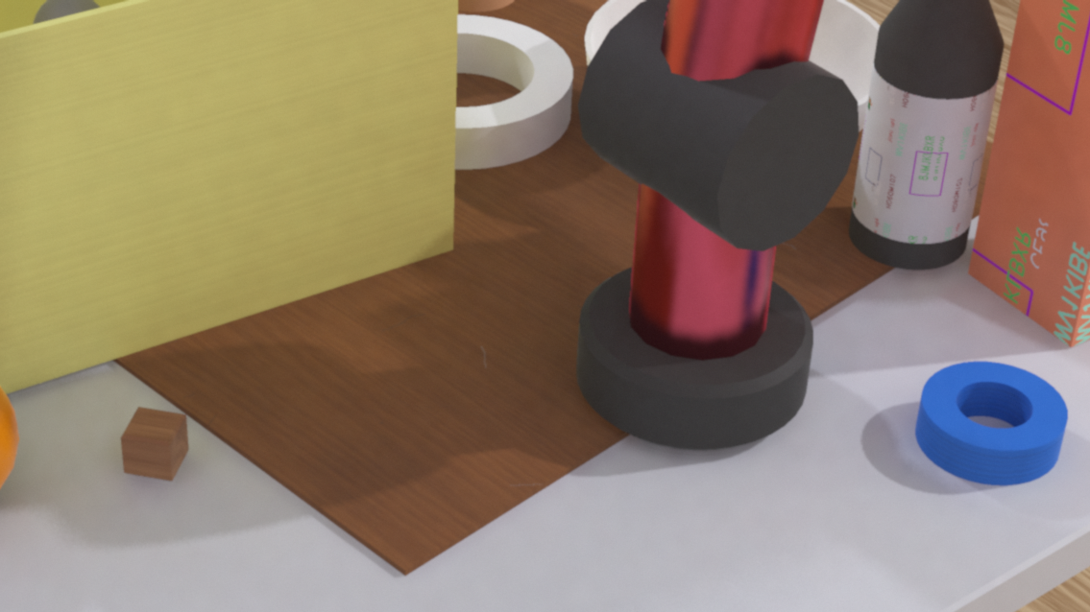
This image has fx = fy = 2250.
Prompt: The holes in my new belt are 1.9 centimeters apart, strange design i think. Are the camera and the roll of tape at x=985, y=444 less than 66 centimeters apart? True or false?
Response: false

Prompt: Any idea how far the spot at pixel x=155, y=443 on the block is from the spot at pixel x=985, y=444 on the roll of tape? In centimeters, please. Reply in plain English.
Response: Straight-line distance, the spot at pixel x=155, y=443 on the block to the spot at pixel x=985, y=444 on the roll of tape: 34.2 centimeters.

